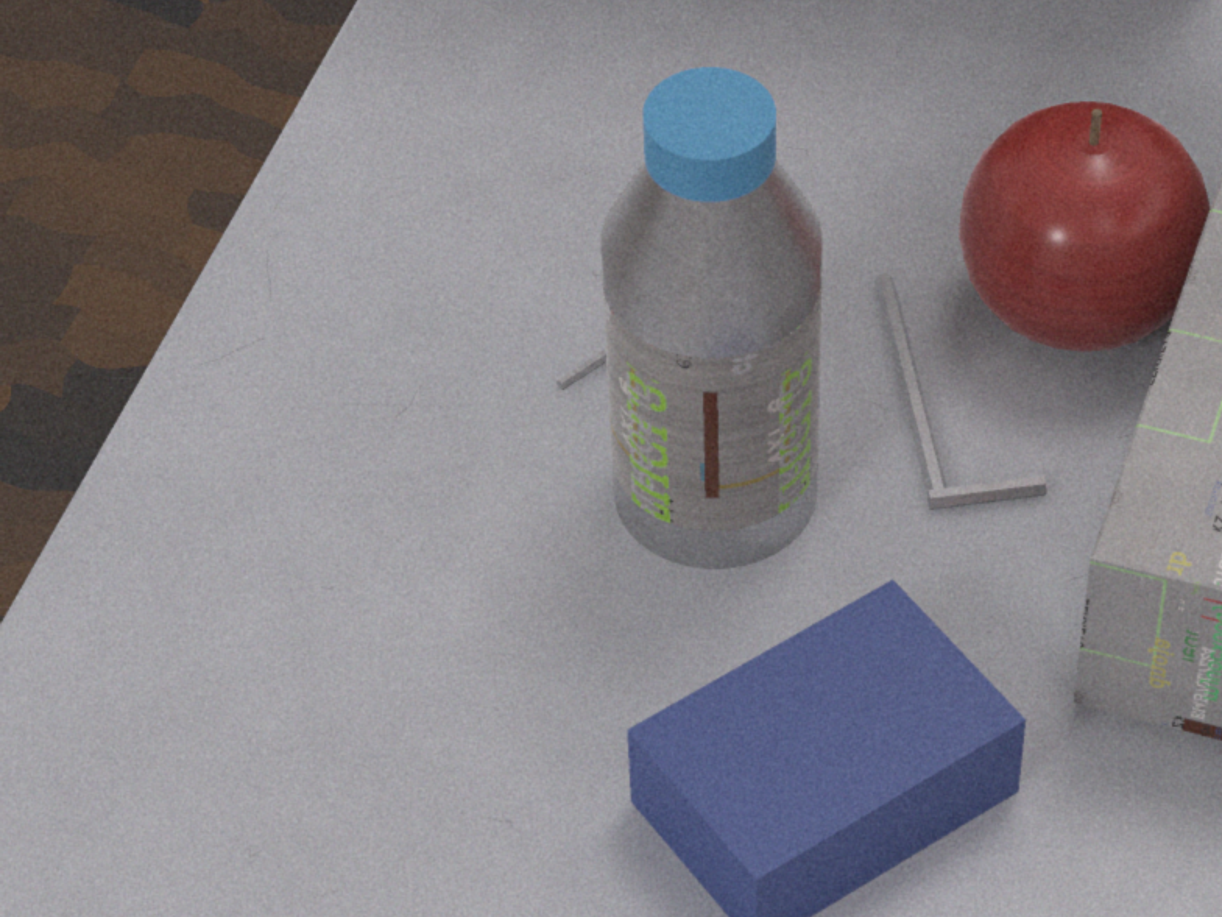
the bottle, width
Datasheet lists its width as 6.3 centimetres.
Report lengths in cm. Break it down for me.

Real size = 6.3 cm (your figure)
Answer: 6.3 cm
